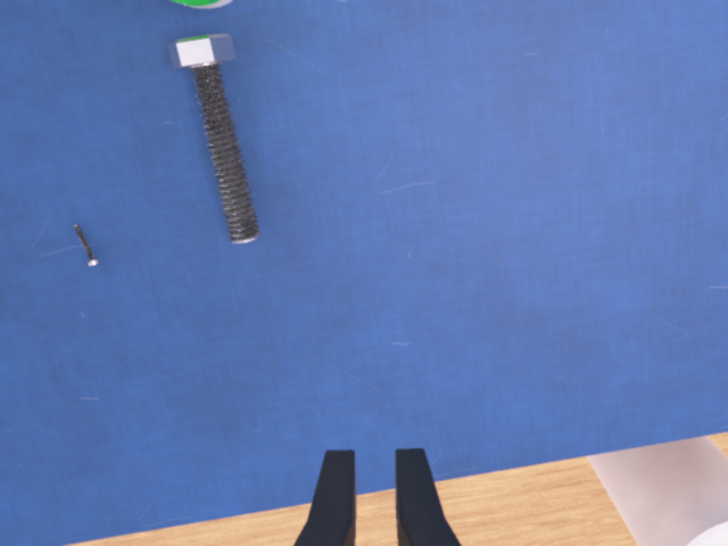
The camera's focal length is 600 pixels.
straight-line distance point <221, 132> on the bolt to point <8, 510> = 0.272 m
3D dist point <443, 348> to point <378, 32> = 0.17 m
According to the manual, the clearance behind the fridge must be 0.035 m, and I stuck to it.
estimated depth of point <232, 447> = 0.359 m
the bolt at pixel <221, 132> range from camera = 0.281 m
